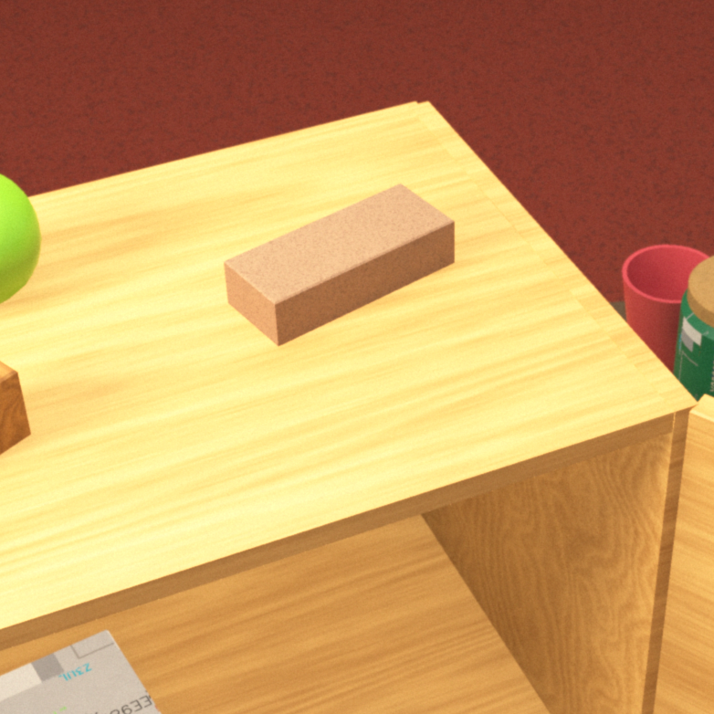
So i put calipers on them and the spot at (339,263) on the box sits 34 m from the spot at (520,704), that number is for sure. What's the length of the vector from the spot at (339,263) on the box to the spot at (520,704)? Roughly 34.1cm. The 34 m figure must have the wrong number or unit.
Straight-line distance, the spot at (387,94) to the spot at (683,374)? Around 200.1cm, point to point.
